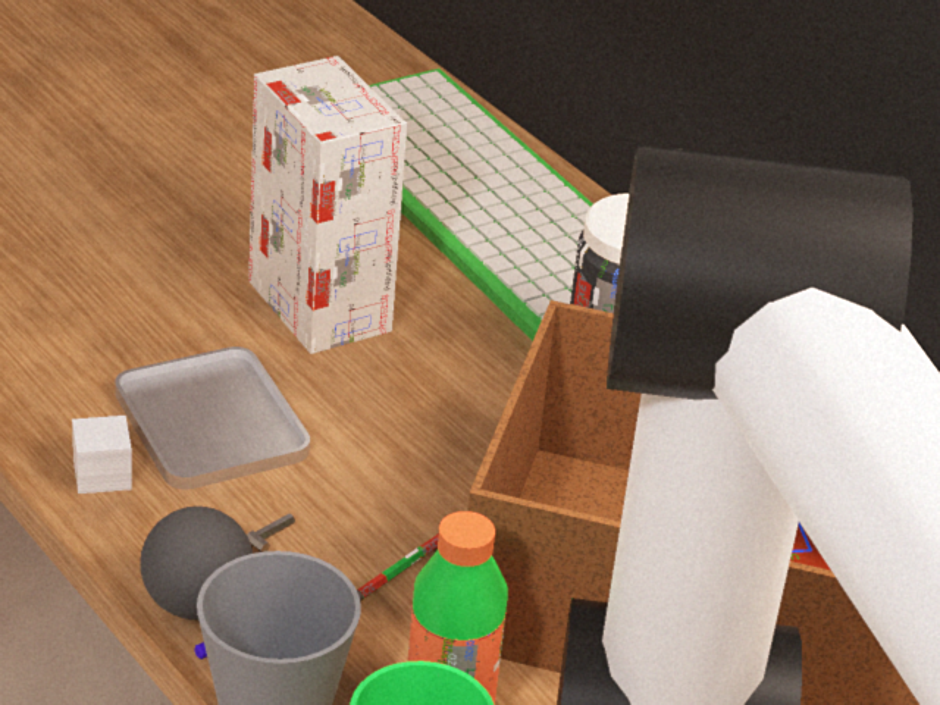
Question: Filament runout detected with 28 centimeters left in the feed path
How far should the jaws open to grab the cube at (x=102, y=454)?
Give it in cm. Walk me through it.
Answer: Distance from the camera ≈ 145.3 cm
Opposite edges: (73, 456), (130, 452)
Size in pixels = √((130 − 73)² + (456 − 452)²) = 57 px
Focal length ≈ 2330 px
Physical size = distance from the camera × size in pixels / focal length = 145.3 × 57 / 2330 = 3.6 cm
